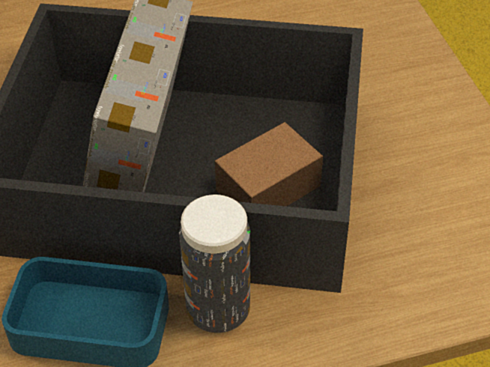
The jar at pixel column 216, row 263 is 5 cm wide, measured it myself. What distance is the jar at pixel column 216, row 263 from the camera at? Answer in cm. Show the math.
Real size: about 5.0 cm (from the question)
Opposite edges: (182, 263), (249, 263)
Size in the image = 249 - 182 = 67 px
Focal length: about 930 px
Depth = focal length * real size / size in the image = 930 * 5.0 / 67 = 69.4 cm
